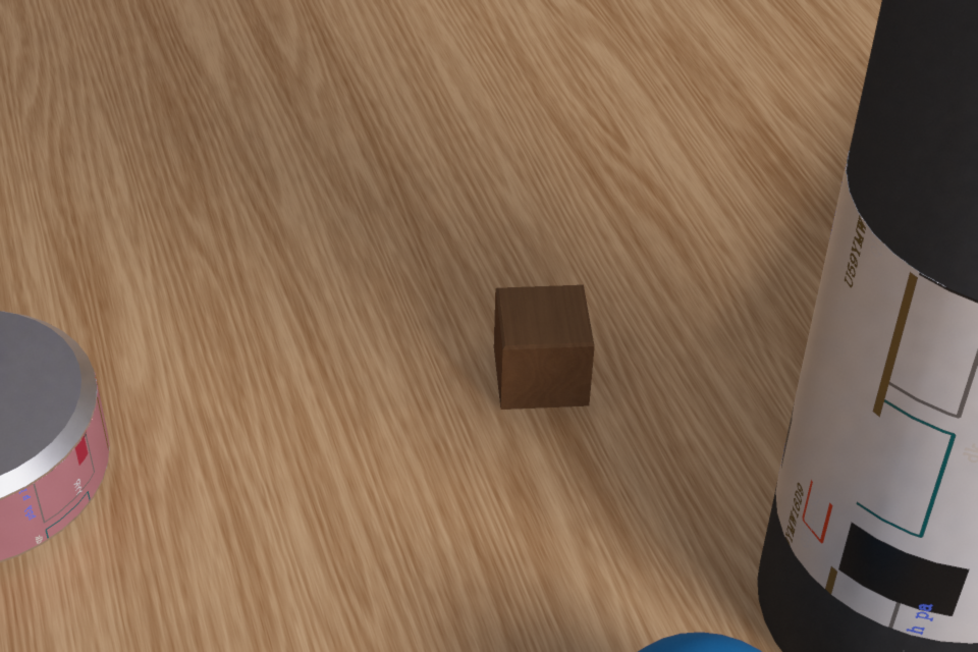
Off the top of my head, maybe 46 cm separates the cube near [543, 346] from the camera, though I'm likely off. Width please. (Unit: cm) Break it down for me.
Depth ≈ 51.3 cm
Opposite edges: (494, 348), (593, 345)
Apparent span = √((593 − 494)² + (348 − 345)²) = 99 px
Focal length ≈ 1590 px
Real span = depth × apparent span ÷ focal length = 51.3 × 99 ÷ 1590 = 3.2 cm
